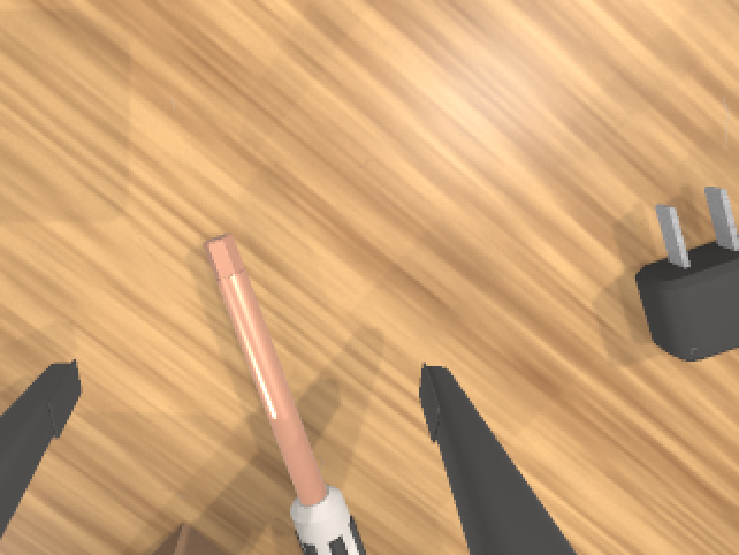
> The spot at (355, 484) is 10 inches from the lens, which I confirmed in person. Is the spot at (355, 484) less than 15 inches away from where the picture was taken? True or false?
True
